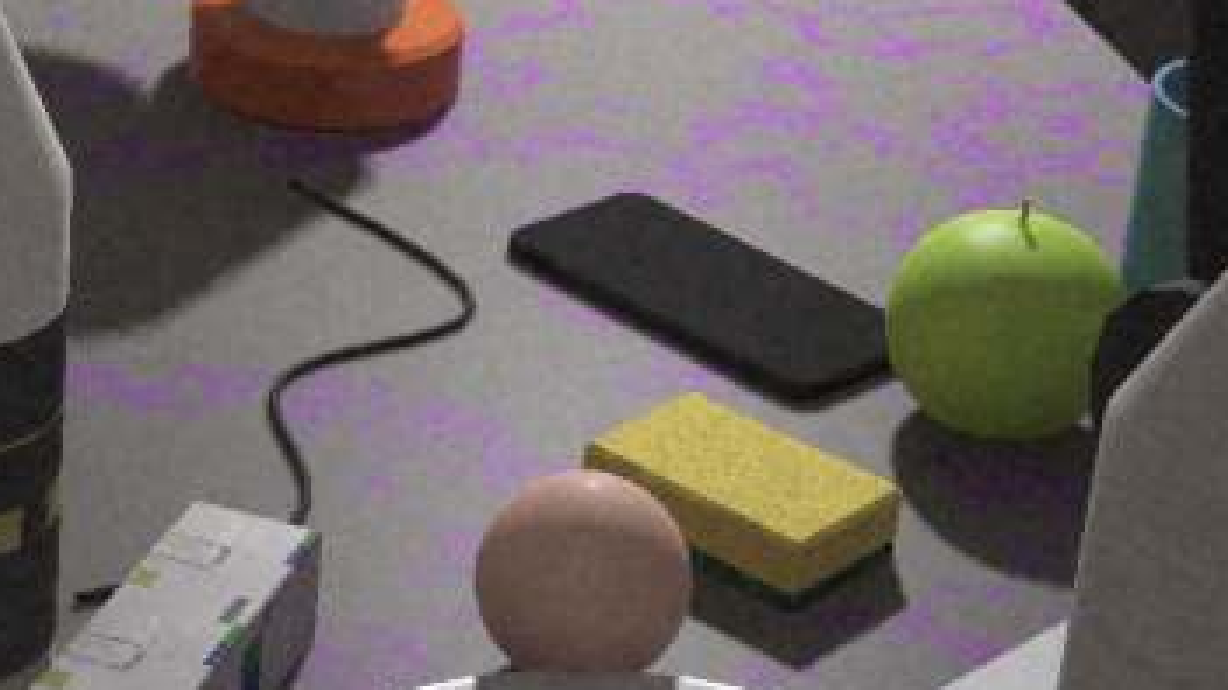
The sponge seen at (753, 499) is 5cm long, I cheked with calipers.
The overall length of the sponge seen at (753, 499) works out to 5cm.
